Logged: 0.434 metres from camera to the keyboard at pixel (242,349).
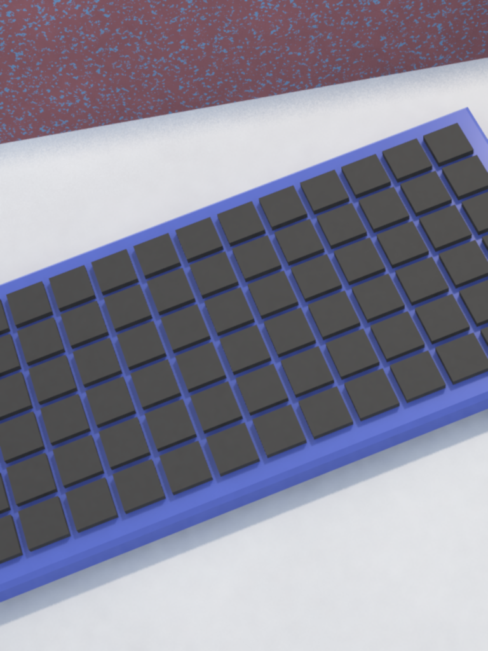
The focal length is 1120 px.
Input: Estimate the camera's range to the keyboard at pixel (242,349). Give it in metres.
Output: 0.434 metres
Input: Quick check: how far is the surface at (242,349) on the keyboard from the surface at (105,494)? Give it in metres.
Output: 0.076 metres
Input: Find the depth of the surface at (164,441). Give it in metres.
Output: 0.42 metres
